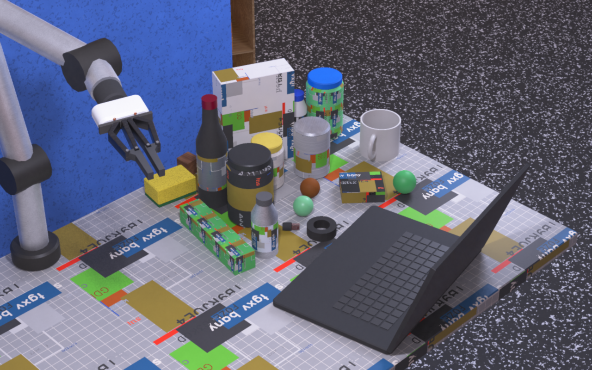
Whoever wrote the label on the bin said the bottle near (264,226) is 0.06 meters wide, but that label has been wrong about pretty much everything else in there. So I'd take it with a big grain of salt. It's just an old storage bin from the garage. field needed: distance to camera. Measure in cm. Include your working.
True size ≈ 4.8 cm
Edges: (251, 225), (277, 224)
Size in pixels = sqrt((277 - 251)^2 + (225 - 224)^2) = 26 px
Focal length ≈ 1200 px
Distance = focal length * true size / size in pixels = 1200 * 4.8 / 26 = 221.5 cm
